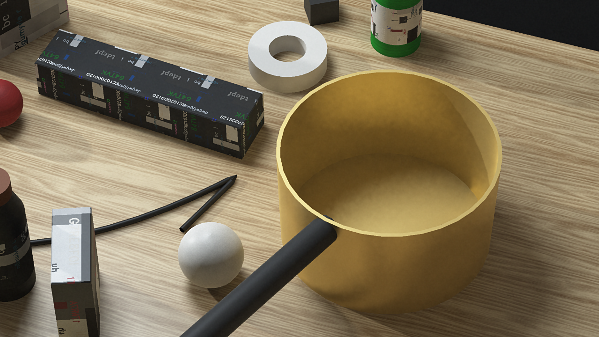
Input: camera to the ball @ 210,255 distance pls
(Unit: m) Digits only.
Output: 1.5
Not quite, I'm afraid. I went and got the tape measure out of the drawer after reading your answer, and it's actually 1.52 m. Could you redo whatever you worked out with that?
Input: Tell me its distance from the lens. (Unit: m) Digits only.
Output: 1.52
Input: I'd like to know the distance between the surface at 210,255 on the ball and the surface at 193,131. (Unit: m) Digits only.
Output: 0.16
